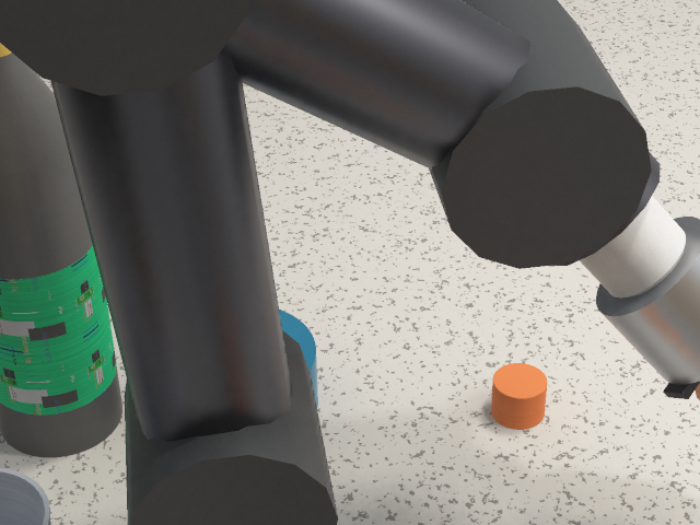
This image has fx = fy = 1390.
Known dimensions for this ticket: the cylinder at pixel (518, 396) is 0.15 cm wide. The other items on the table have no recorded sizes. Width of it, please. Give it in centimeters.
About 3.7 cm, going by the photo. Is 0.15 cm a typo?
